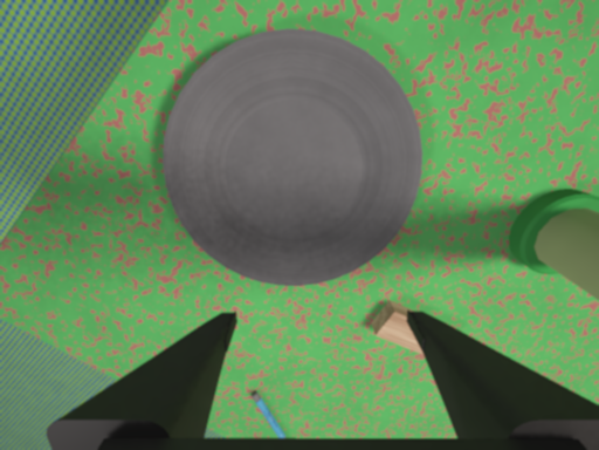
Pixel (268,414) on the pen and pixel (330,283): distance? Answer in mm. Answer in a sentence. The distance is about 226 mm.
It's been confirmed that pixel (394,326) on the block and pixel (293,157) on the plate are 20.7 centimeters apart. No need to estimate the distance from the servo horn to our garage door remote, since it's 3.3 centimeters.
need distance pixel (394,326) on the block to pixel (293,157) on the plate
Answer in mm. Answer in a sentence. The stated value is 207 mm.
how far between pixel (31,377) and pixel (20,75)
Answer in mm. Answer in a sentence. I get 1512 mm.
